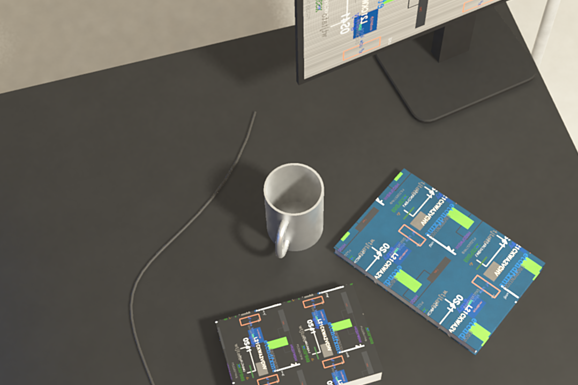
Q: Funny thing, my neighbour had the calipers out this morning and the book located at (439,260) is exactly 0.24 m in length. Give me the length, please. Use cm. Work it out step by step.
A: Actual span = 24.0 cm (your figure)
So the length is 24.0 cm.
